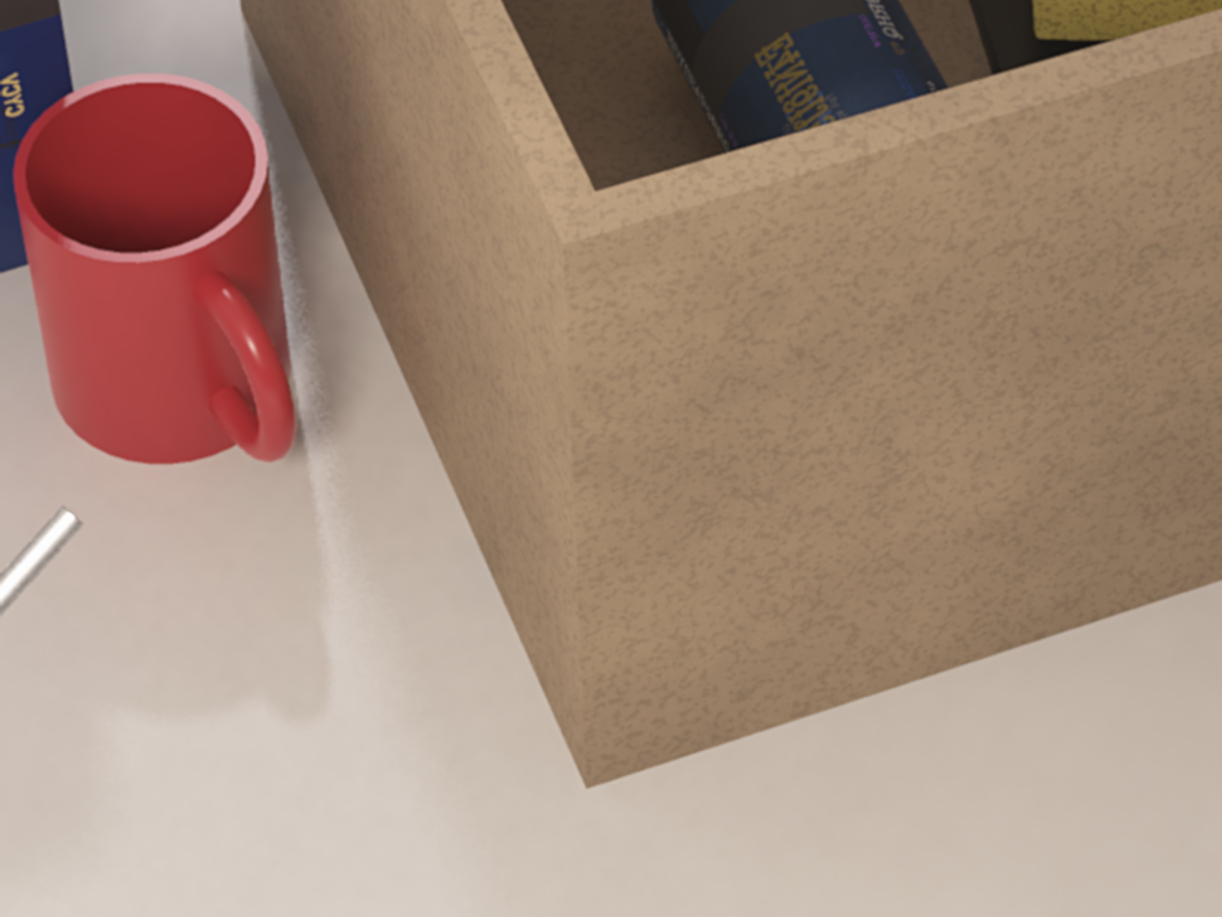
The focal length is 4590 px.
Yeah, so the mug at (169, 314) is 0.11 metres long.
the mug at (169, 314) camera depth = 1.24 metres
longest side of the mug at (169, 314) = 0.11 metres
